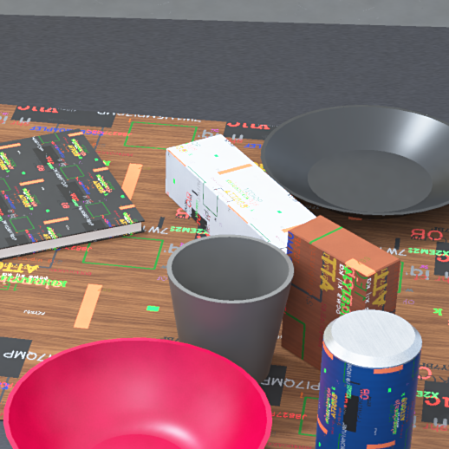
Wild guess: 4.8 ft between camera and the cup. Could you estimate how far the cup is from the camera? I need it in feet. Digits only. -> 4.1
